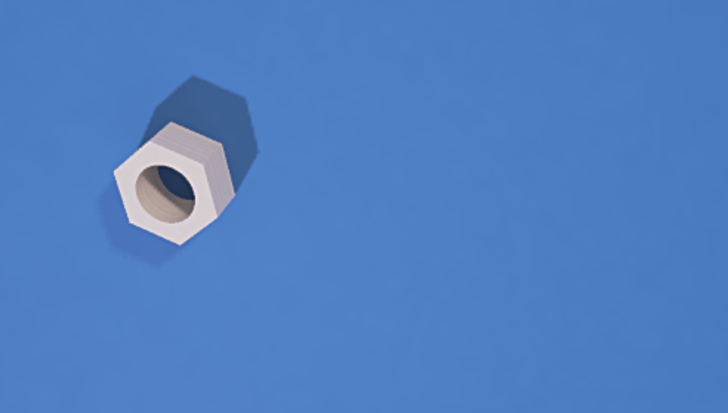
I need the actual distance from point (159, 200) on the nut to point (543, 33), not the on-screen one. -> 6.7 cm.
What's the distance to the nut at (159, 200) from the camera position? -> 14.3 cm.
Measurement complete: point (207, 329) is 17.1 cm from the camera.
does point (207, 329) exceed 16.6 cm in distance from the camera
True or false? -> True.
